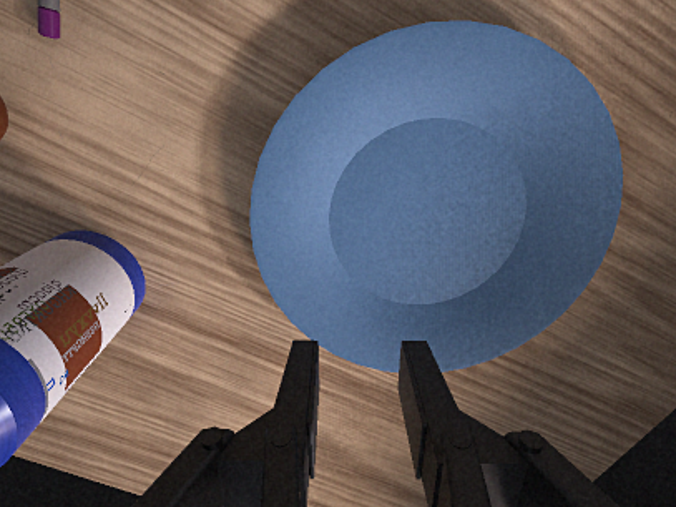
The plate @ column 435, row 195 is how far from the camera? About 21.4 centimeters
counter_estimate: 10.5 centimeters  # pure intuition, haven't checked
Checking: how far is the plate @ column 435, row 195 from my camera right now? About 21.4 centimeters
